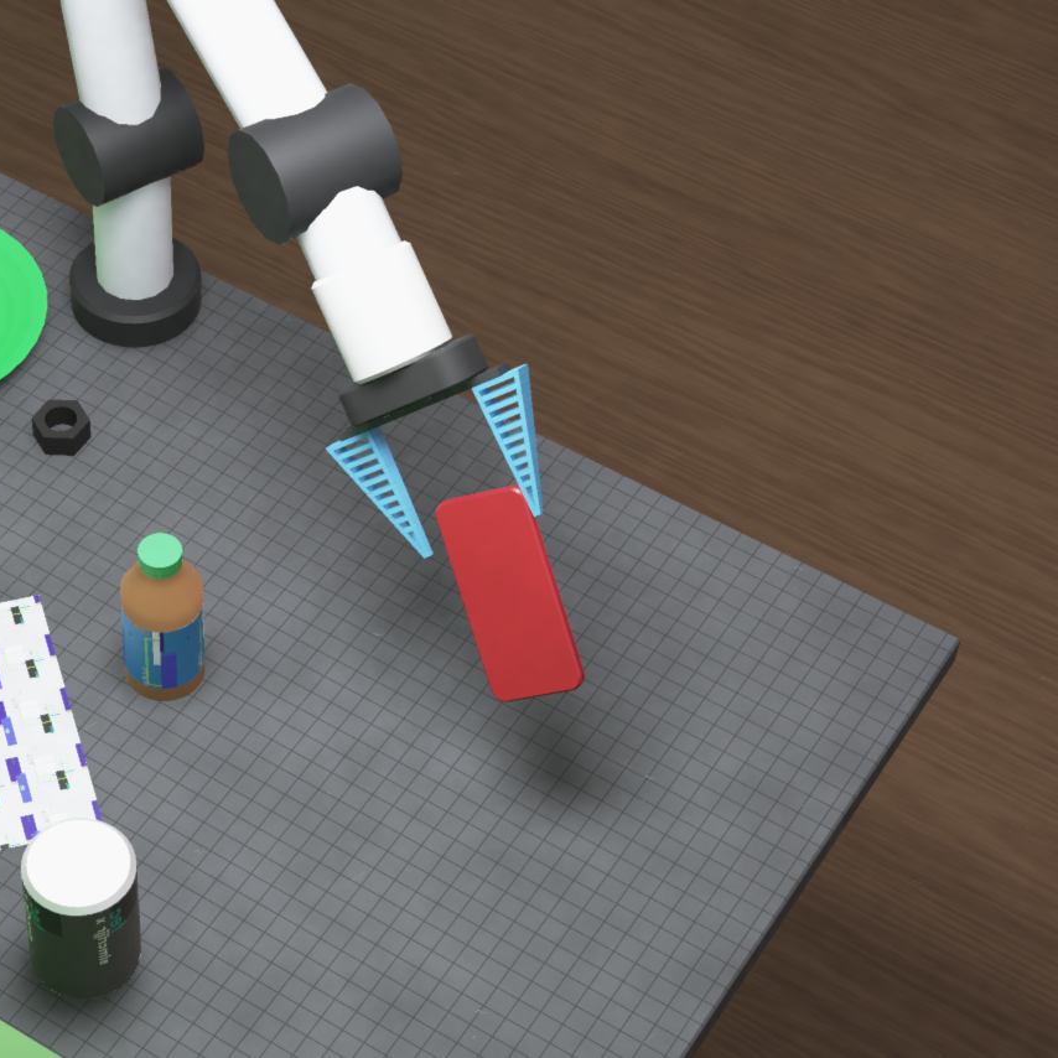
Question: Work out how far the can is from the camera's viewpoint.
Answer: 194 cm

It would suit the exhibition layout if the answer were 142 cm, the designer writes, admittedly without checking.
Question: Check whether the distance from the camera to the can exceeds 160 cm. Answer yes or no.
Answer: Yes

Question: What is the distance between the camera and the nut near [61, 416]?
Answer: 234 cm

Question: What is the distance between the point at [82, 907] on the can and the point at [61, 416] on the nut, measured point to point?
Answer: 52 cm

